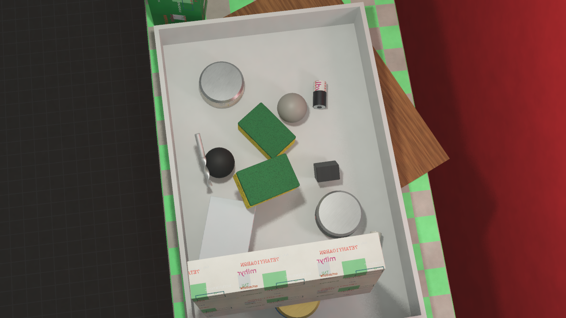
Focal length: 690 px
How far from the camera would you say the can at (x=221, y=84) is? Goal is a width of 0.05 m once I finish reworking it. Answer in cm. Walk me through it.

True span ≈ 8.4 cm
Endpoints: (199, 84), (243, 84)
Span in pixels = 243 − 199 = 44 px
Depth = focal length × true span / span in pixels = 690 × 8.4 / 44 = 131.7 cm
